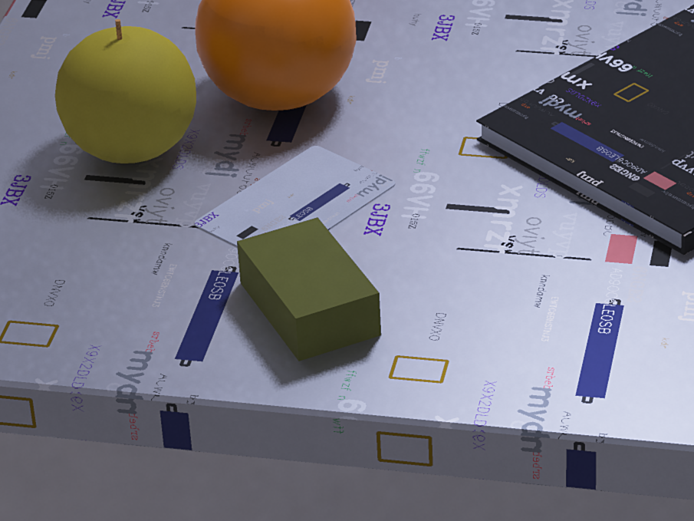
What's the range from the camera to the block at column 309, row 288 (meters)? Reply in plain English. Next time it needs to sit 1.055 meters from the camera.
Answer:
Close to 1.189 meters.
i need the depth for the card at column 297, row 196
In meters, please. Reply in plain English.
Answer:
Depth: 1.288 meters.
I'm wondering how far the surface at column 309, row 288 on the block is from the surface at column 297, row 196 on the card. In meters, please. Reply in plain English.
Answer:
My estimate is 0.109 meters.
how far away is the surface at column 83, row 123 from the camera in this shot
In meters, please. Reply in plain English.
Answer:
The depth is 1.288 meters.
